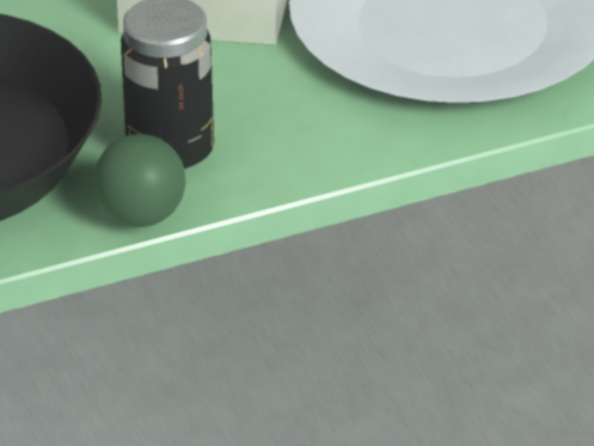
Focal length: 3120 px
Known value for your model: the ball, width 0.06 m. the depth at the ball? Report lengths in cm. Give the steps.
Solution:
True span ≈ 6.0 cm (given)
Endpoints: (93, 180), (184, 180)
Span in pixels = 184 - 93 = 91 px
Distance from the camera = focal length · true span / span in pixels = 3120 · 6.0 / 91 = 205.7 cm
